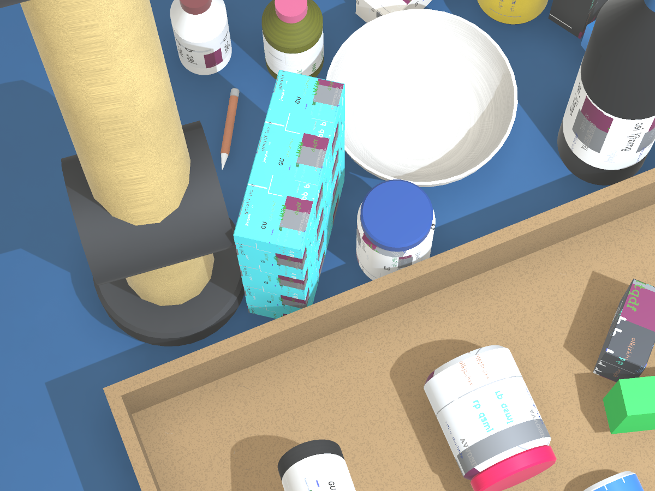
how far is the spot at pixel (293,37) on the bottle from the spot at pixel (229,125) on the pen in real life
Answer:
0.12 m.
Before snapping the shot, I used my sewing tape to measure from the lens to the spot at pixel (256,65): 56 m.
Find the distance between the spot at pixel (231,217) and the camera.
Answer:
1.47 m.
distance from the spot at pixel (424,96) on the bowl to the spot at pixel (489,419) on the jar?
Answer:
0.35 m.
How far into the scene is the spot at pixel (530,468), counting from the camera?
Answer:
1.31 m.
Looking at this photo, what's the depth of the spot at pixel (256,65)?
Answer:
Roughly 1.53 m. The 56 m figure must have the wrong number or unit.
